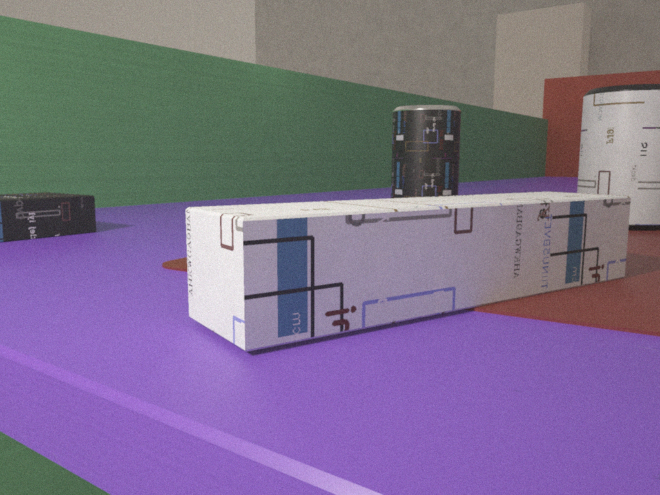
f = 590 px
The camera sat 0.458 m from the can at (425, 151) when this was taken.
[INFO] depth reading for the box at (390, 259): 0.141 m
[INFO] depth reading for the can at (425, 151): 0.458 m
